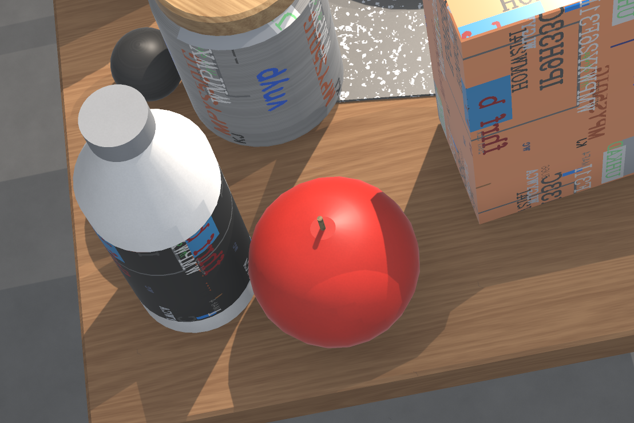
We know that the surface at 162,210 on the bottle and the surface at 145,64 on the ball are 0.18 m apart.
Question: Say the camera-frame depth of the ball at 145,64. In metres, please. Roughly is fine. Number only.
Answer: 0.86

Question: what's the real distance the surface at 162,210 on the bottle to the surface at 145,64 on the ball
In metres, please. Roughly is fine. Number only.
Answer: 0.18

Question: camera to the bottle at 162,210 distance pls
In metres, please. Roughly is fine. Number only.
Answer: 0.71

